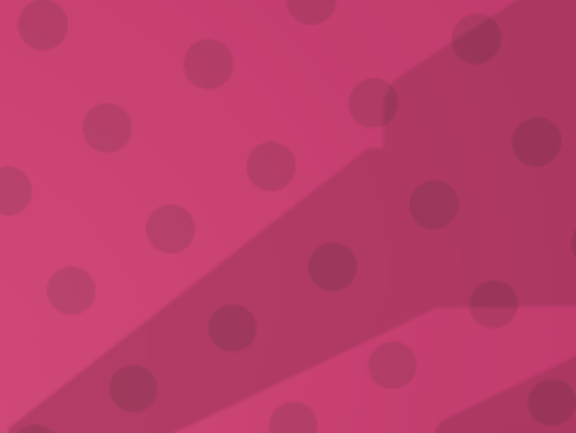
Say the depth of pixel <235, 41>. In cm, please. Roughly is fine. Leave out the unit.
16
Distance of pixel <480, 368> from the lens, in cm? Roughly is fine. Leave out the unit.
17
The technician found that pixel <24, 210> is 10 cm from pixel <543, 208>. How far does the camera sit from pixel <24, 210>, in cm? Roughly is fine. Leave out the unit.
15
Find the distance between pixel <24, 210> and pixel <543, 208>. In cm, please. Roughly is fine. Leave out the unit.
10
